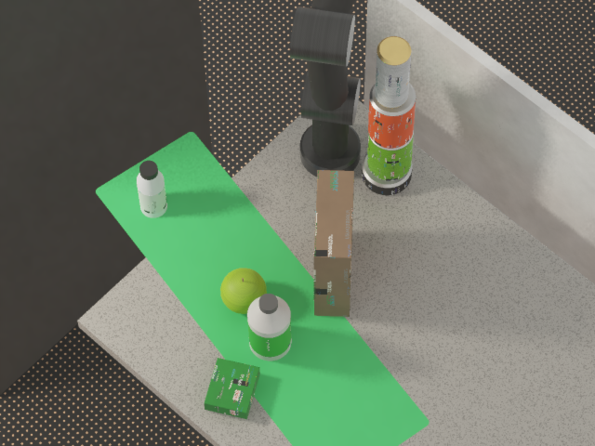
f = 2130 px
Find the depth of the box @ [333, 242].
Around 331 cm.

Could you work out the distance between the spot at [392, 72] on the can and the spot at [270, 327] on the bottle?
~45 cm

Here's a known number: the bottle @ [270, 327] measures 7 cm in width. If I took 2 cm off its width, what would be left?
It works out to 5 cm.

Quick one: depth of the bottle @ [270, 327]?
It's 353 cm away.

